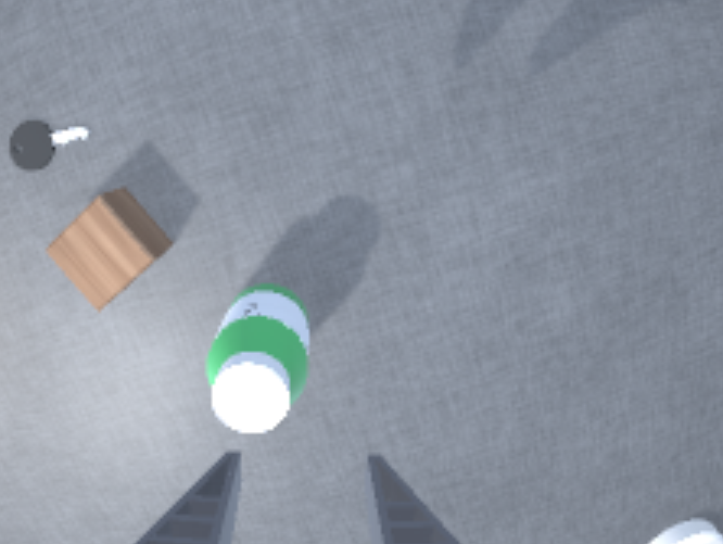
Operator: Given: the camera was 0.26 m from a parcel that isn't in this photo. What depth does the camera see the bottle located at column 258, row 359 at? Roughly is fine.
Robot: 0.21 m
